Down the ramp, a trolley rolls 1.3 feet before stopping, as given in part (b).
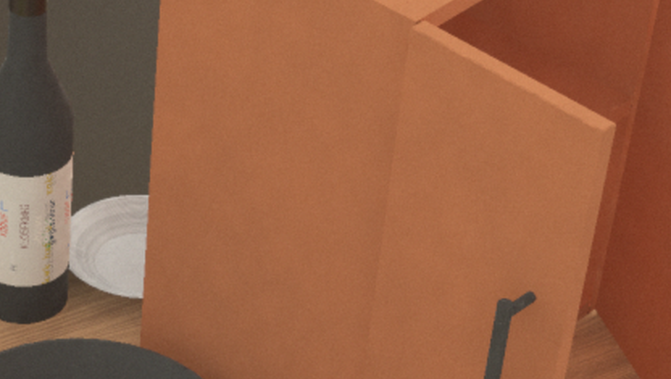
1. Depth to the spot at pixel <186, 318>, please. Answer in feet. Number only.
6.1
